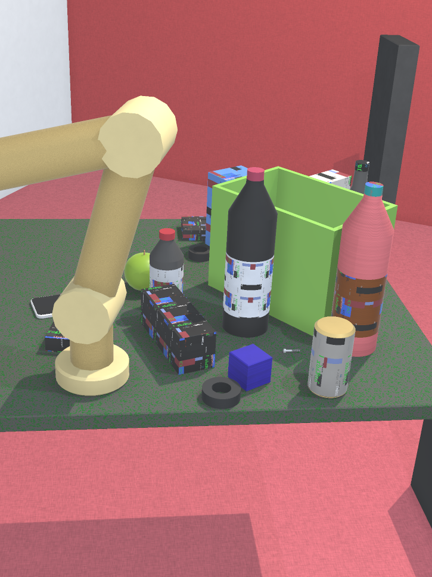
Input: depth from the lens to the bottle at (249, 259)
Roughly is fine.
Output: 137 centimeters
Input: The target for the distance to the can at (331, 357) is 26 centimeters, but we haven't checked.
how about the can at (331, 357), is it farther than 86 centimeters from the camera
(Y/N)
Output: Y
